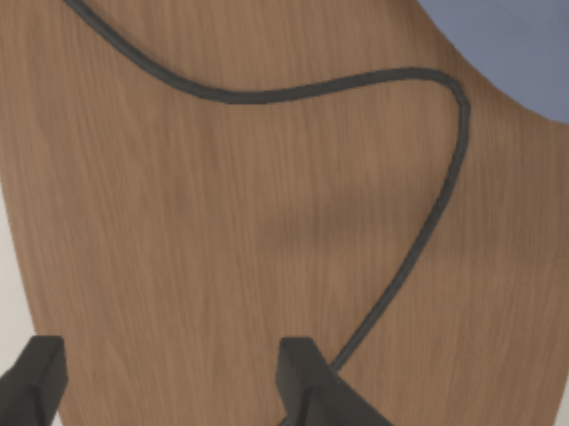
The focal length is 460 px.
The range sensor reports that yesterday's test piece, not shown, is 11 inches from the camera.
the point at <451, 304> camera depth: 9 inches
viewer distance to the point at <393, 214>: 8 inches
